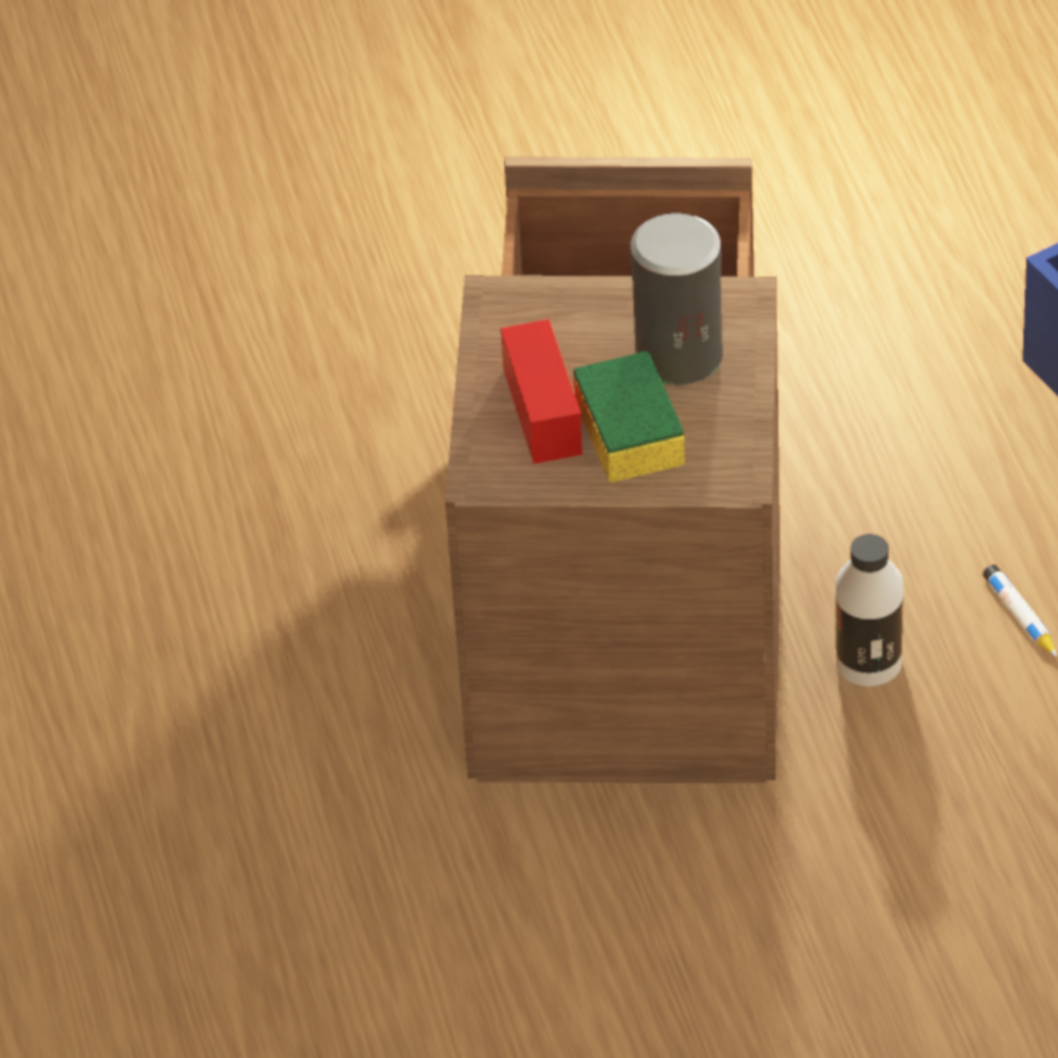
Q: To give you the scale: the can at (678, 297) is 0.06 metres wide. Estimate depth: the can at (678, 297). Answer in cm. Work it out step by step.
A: Real span: about 6.0 cm, as given
Edge pixels: (634, 301), (721, 297)
Span in pixels = sqrt((721 - 634)^2 + (301 - 297)^2) = 87 px
Focal length: about 4990 px
Depth = focal length * real span / span in pixels = 4990 * 6.0 / 87 = 344.1 cm
